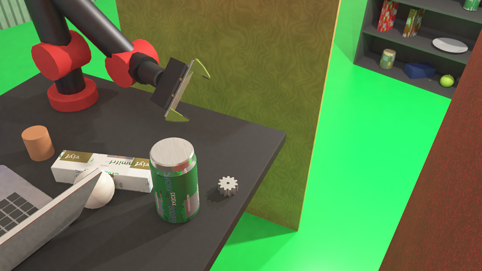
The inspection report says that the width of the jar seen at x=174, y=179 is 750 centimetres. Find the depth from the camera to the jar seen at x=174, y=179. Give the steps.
750 centimetres can't be right, so I'll go by the picture.
Real span ≈ 6.9 cm
Opposite edges: (152, 184), (197, 176)
Span in the image = √((197 − 152)² + (184 − 176)²) = 46 px
Focal length ≈ 390 px
Depth = focal length × real span / span in the image = 390 × 6.9 / 46 = 58.5 cm
